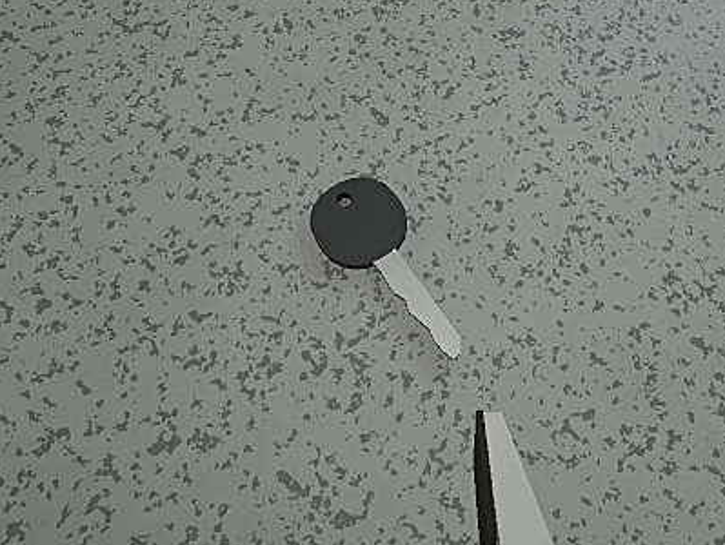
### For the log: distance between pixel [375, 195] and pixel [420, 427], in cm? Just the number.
6

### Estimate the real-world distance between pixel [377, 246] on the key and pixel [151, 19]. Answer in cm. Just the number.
10.3

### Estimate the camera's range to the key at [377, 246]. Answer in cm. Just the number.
13

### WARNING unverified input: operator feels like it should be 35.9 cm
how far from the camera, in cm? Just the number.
13

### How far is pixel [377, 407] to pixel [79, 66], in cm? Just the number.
13.1

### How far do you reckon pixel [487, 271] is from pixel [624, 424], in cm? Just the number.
4.9

